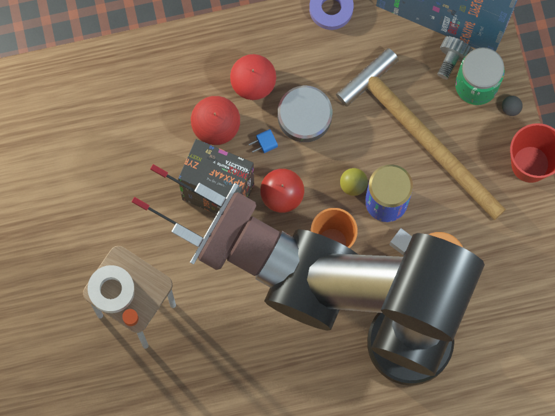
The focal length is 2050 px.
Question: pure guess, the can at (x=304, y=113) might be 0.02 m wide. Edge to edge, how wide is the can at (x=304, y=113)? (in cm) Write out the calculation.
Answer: Distance ≈ 317.4 cm
Opposite edges: (278, 114), (331, 114)
Span in the image = 331 - 278 = 53 px
True span = distance × span in the image / focal length = 317.4 × 53 / 2050 = 8.2 cm
